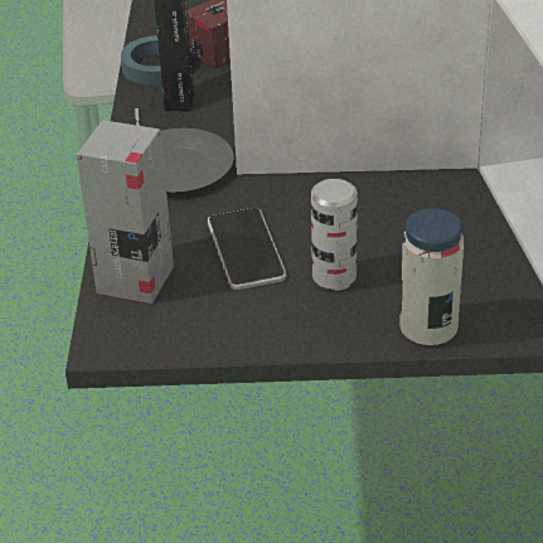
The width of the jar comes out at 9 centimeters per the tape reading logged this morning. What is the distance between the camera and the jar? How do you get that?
Real size = 9.0 cm (given)
Endpoints: (402, 274), (460, 278)
Size in the image = sqrt((460 - 402)**2 + (278 - 274)**2) = 58 px
Focal length ~ 1300 px
Distance = focal length * real size / size in the image = 1300 * 9.0 / 58 = 201.7 cm
